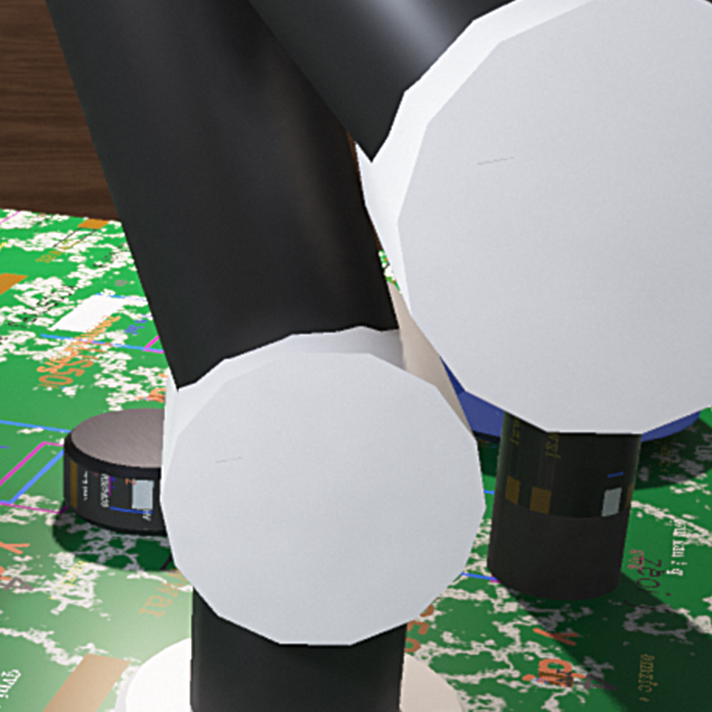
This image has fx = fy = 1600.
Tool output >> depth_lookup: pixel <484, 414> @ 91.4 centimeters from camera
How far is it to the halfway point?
45.7 centimeters
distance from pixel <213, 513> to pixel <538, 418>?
13.4 centimeters
